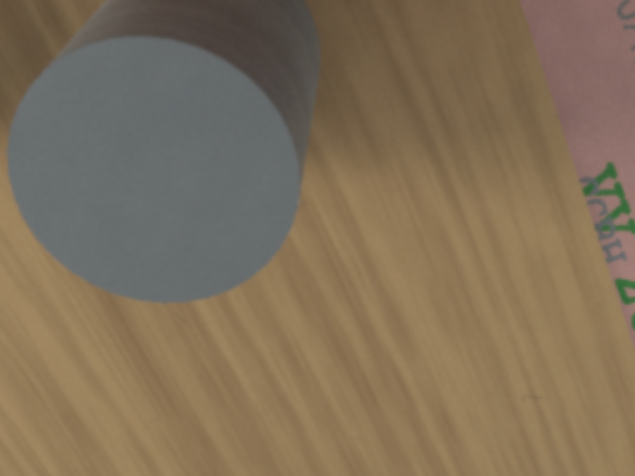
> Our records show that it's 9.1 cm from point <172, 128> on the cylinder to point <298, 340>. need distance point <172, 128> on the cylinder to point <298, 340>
9.1 cm
